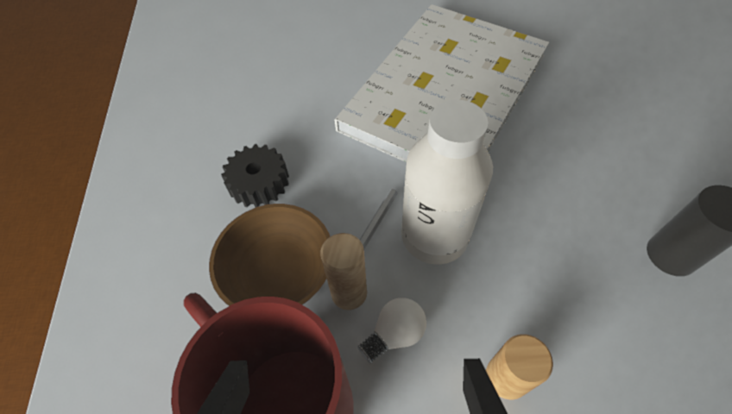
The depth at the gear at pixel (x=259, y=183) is 344 mm.
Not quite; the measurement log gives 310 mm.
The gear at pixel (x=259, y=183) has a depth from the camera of 310 mm.
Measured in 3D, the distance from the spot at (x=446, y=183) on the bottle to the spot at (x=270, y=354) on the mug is 138 mm.
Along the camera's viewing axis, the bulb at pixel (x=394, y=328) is 246 mm out.
